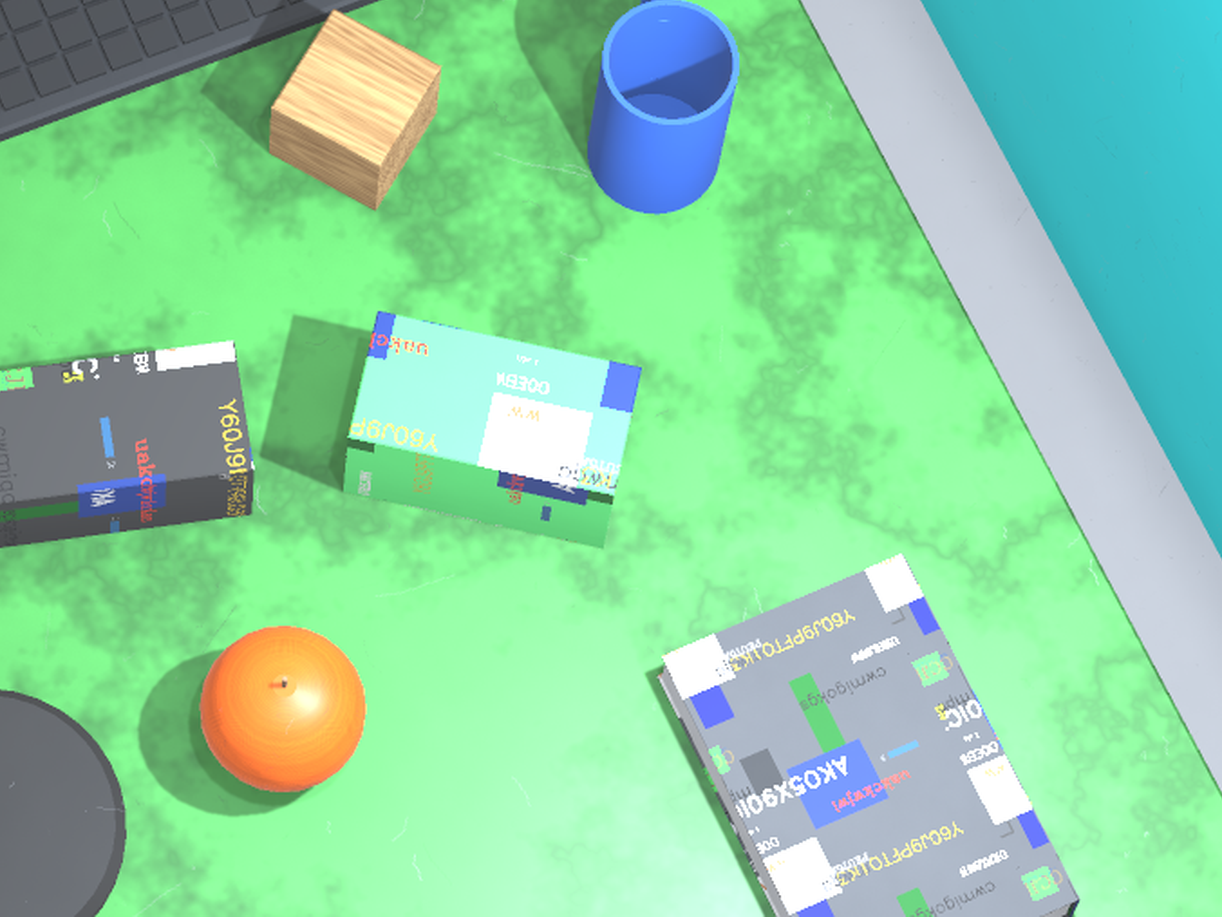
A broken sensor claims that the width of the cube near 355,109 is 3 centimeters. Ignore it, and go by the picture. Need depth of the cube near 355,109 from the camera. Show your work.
Physical span ≈ 7.0 cm
Opposite edges: (291, 75), (416, 143)
Span in the image = sqrt((416 - 291)^2 + (143 - 75)^2) = 142 px
Focal length ≈ 6570 px
Distance = focal length * physical span / span in the image = 6570 * 7.0 / 142 = 323.9 cm
